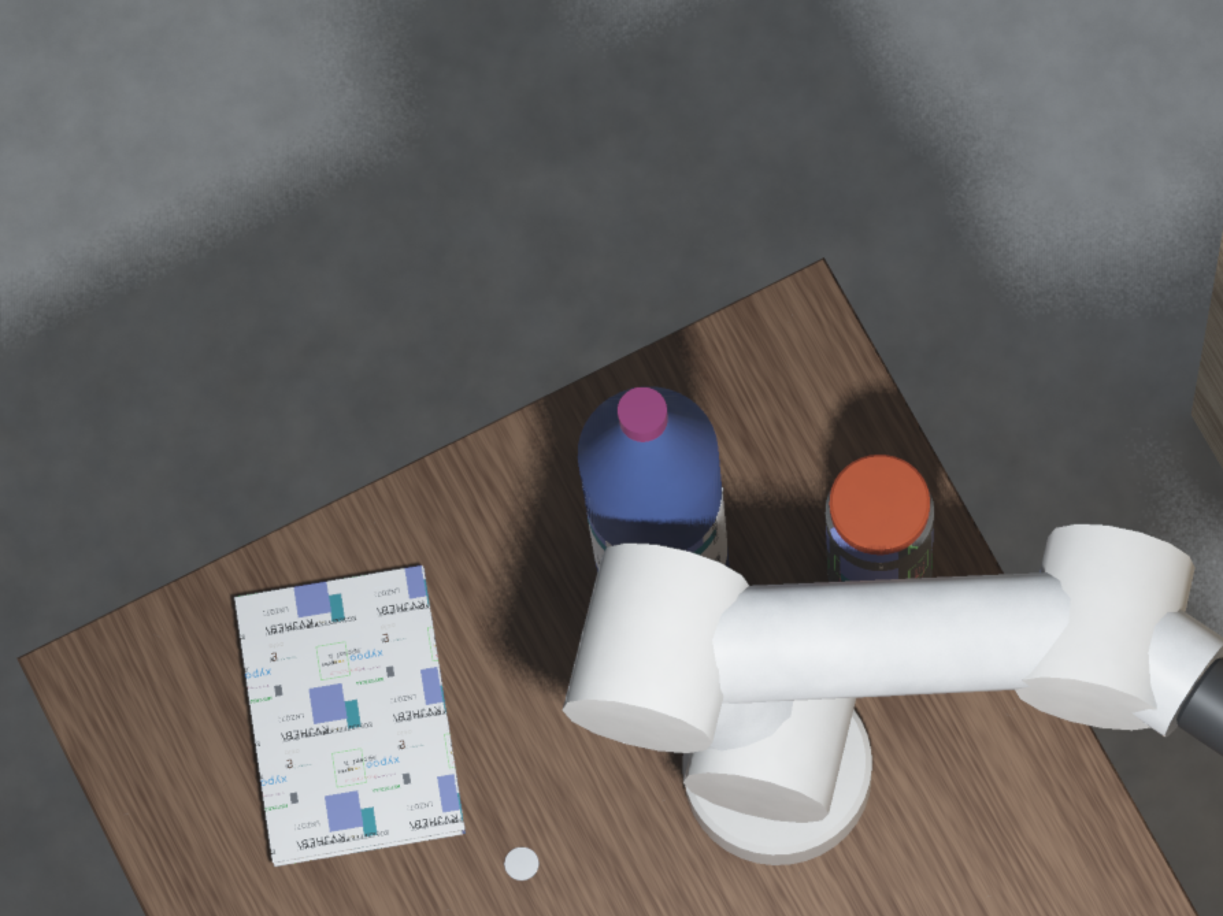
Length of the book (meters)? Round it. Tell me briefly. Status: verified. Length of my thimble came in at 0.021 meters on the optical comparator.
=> Along its longest axis, the book measures 0.2 meters.
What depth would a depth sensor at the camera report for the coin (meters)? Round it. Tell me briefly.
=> The camera sees the coin at a depth of 3.3 meters.
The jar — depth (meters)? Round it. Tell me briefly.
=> The distance between the lens and the jar is 3.2 meters.
